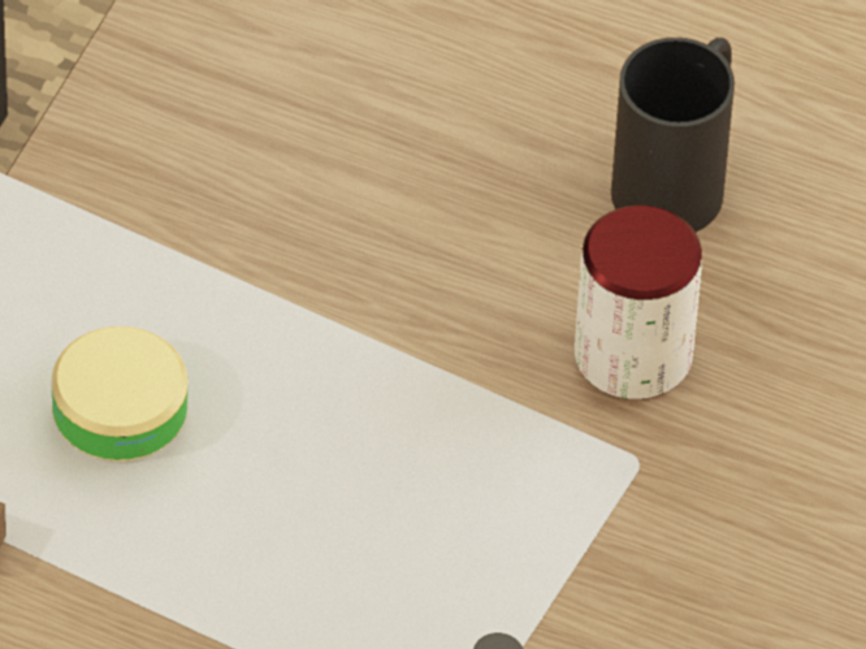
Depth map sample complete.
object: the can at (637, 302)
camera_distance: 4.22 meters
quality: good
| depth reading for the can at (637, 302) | 4.22 meters |
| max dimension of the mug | 0.11 meters |
